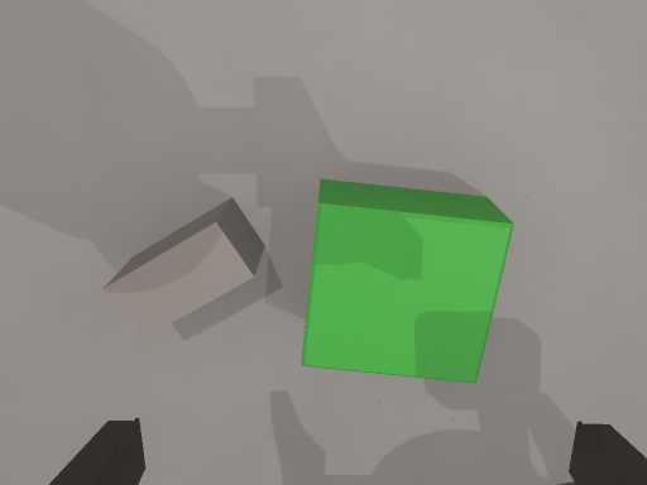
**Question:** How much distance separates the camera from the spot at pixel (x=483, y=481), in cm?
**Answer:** ~22.2 cm

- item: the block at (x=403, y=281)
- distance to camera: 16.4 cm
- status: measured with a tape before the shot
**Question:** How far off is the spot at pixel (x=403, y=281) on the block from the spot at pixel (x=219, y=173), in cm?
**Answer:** ~7.2 cm

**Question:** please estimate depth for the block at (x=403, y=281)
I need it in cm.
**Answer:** 16.4 cm

